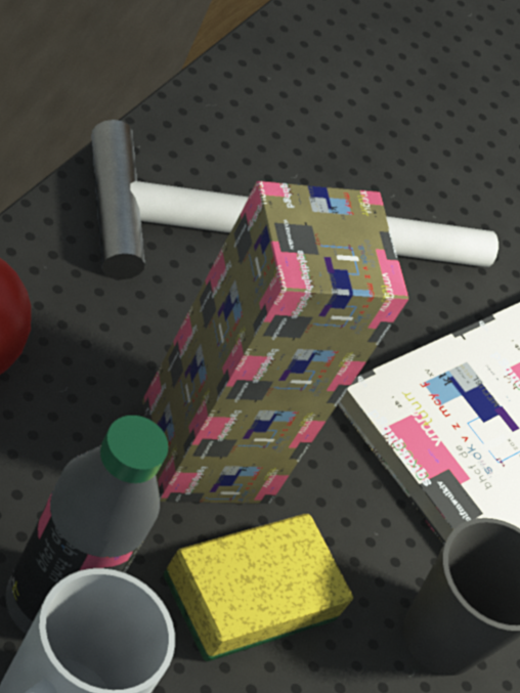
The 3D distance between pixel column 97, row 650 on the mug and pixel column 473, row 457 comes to 11.5 inches.
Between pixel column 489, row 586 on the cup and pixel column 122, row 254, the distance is 11.7 inches.
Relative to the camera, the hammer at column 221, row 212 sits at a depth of 45 inches.
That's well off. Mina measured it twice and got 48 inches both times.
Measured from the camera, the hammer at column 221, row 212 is 48 inches away.
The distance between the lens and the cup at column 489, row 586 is 43.2 inches.
